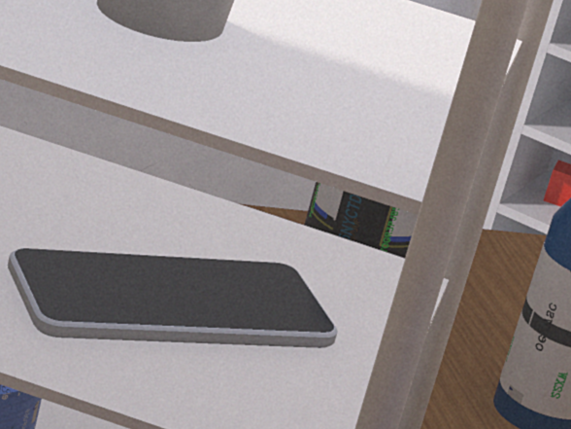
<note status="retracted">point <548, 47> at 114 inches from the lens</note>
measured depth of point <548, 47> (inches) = 120
